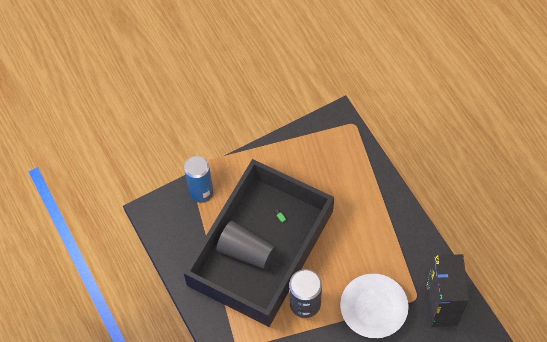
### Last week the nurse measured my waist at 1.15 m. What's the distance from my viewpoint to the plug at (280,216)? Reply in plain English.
The range from the camera to the plug at (280,216) is 2.28 m.

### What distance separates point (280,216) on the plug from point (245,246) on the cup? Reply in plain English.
Going straight from point (280,216) on the plug to point (245,246) on the cup covers 0.13 m.

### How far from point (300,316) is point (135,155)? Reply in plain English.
In the real scene, point (135,155) and point (300,316) are separated by 1.13 m, point to point.

